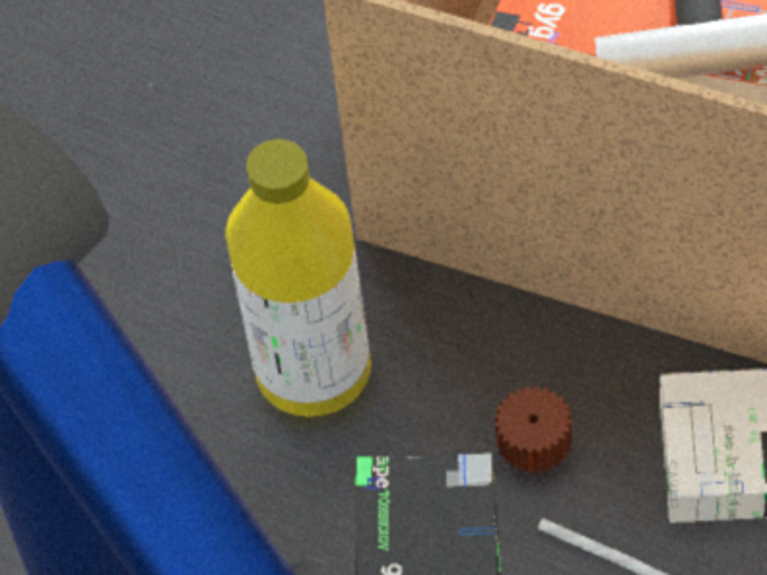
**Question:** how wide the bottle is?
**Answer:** 6cm

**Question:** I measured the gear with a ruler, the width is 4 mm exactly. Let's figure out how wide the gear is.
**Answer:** About 4cm, going by the photo. Is 4 mm a typo?

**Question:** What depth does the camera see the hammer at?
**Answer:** 140cm

